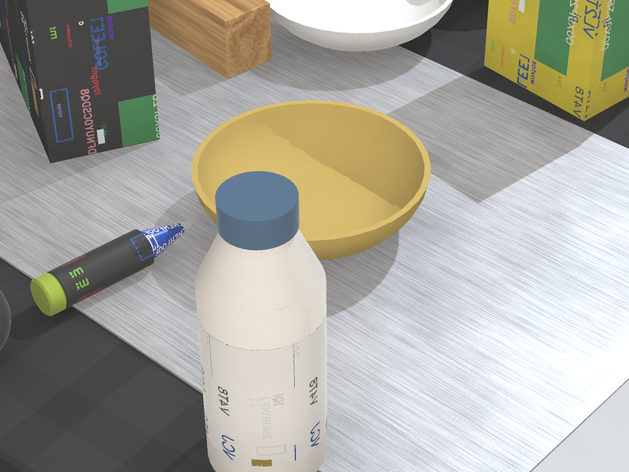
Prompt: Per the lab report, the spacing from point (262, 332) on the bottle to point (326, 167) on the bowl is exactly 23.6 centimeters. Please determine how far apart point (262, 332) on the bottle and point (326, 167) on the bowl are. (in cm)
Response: 23.6 centimeters

